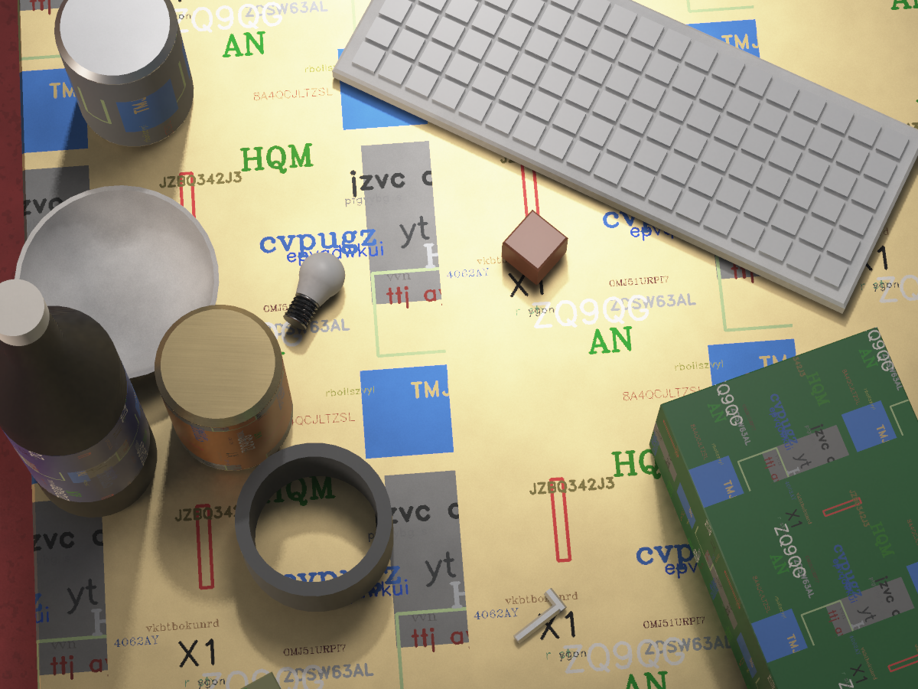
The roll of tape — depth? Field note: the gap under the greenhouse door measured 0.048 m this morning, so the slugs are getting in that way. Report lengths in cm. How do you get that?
True size ≈ 9.2 cm
Endpoints: (241, 551), (390, 502)
Size in pixels = √((390 - 241)² + (551 - 502)²) = 157 px
Focal length ≈ 2550 px
Distance from the camera = focal length · true size / size in pixels = 2550 · 9.2 / 157 = 149.4 cm
